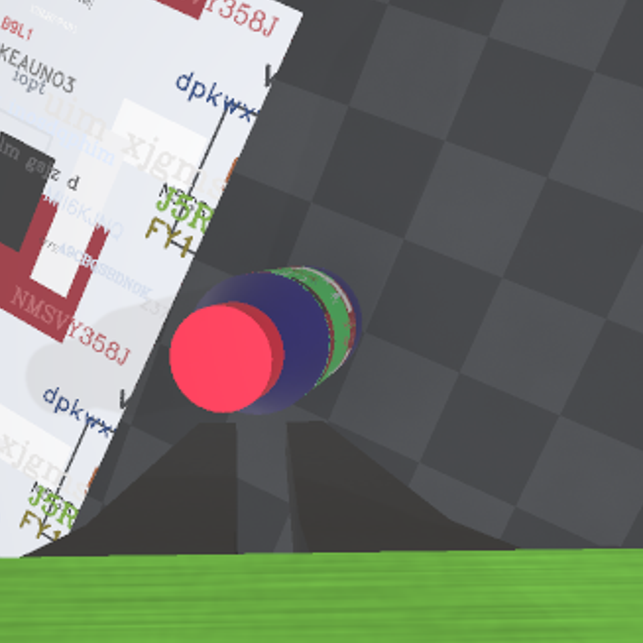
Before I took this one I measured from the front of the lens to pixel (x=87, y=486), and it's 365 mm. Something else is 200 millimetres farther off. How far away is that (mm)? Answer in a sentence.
It works out to 565 millimetres.
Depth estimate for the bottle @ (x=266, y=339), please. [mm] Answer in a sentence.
Seen from the camera, the bottle @ (x=266, y=339) lies at a depth of 230 millimetres.
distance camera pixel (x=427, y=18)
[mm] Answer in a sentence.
Seen from the camera, pixel (x=427, y=18) lies at a depth of 317 millimetres.
